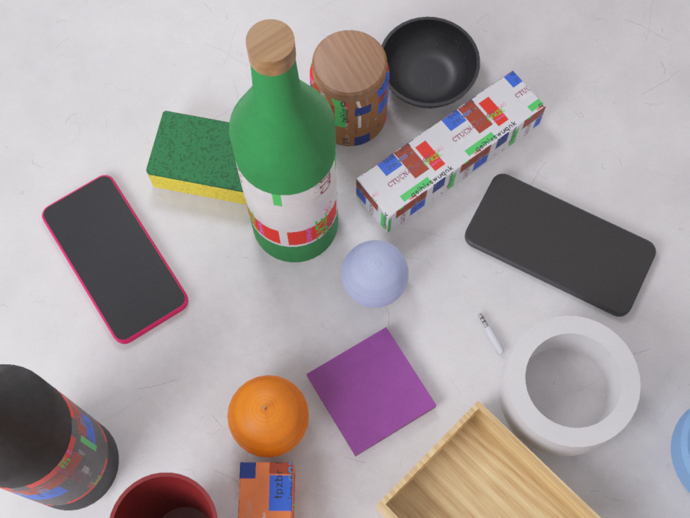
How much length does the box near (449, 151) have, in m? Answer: 0.179 metres
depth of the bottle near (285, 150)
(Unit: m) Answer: 0.701 metres
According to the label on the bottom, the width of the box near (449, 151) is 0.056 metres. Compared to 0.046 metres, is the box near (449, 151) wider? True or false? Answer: true
